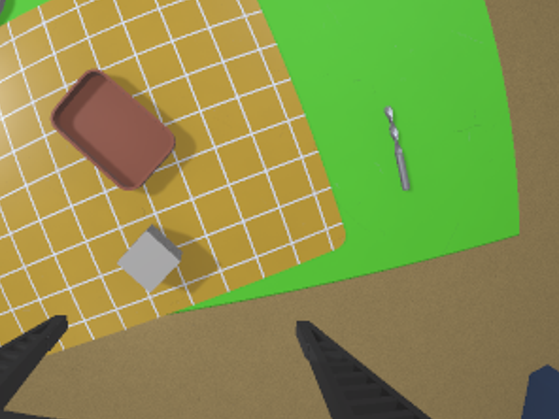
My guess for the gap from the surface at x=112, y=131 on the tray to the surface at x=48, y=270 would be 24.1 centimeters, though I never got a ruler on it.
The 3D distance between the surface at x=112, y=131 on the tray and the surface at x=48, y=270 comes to 14.1 centimeters.
